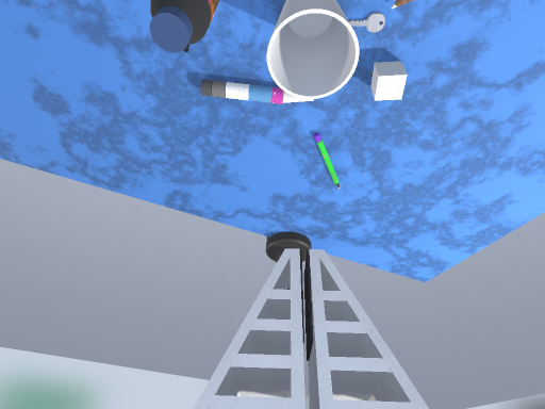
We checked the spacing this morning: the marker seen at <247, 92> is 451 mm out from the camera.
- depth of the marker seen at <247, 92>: 451 mm
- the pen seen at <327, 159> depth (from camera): 545 mm
